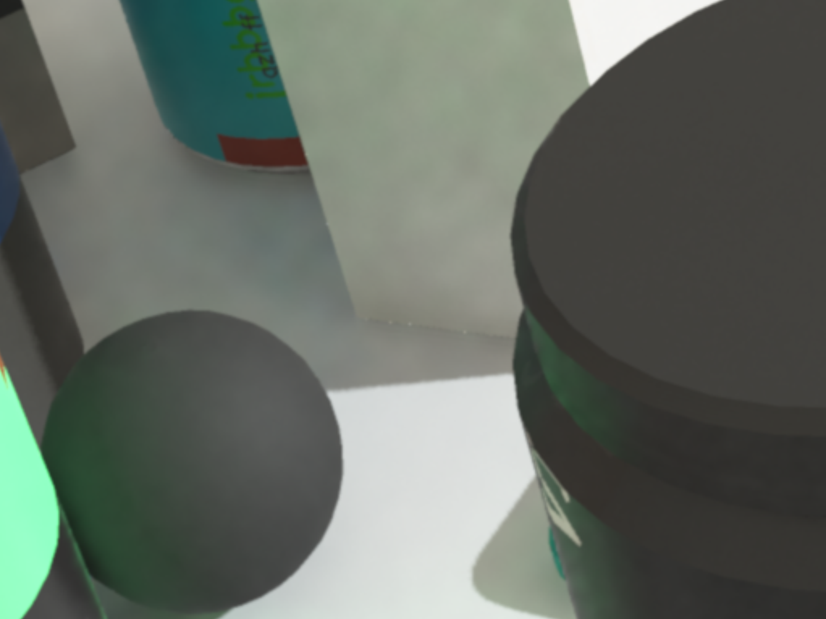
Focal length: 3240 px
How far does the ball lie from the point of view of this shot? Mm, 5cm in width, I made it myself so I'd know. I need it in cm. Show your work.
True size ≈ 5.0 cm (given)
Edge pixels: (65, 513), (332, 405)
Size in pixels = √((332 − 65)² + (513 − 405)²) = 288 px
Distance = focal length × true size / size in pixels = 3240 × 5.0 / 288 = 56.2 cm
